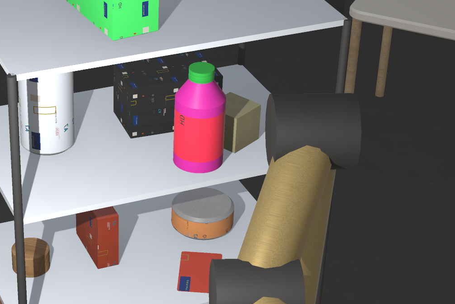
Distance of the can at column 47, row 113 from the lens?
About 1.48 meters.

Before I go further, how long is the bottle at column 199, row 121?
Estimated 0.13 meters.

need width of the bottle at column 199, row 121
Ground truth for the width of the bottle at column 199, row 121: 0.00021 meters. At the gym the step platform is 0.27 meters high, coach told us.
That 0.00021 meters doesn't fit this picture. I'd estimate 0.06 meters.

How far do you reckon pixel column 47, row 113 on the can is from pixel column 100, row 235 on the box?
About 0.2 meters apart.

